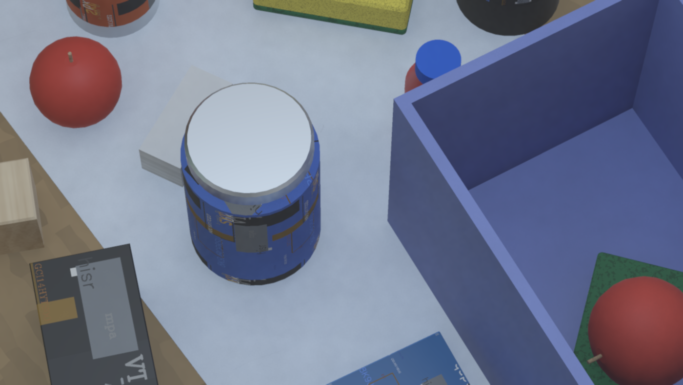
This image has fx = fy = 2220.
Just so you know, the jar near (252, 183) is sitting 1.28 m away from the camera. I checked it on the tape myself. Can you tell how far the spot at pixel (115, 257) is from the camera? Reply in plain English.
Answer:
The camera is 1.32 m from the spot at pixel (115, 257).
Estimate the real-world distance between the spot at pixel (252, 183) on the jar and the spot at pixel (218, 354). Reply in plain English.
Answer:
0.14 m
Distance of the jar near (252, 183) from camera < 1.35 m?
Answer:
yes
